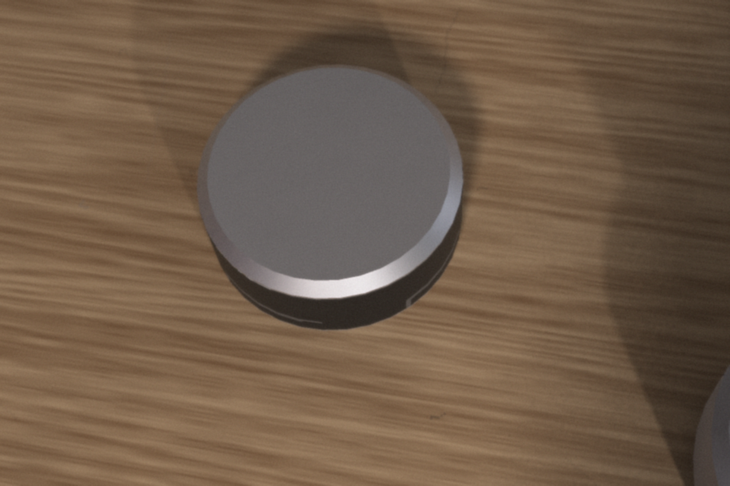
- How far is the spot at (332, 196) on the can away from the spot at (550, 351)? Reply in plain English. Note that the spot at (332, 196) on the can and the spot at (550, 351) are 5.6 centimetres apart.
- Measured in 3D, the distance from the spot at (332, 196) on the can to the spot at (550, 351) is 5.6 centimetres.
